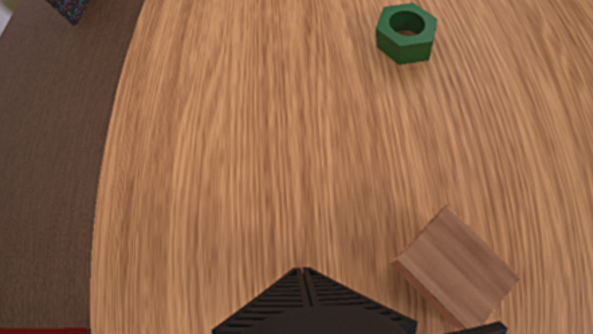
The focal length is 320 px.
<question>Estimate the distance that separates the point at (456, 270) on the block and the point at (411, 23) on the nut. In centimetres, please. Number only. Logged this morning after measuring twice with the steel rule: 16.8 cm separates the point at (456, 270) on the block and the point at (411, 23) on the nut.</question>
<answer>16.8</answer>
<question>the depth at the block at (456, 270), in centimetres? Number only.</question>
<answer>11.6</answer>
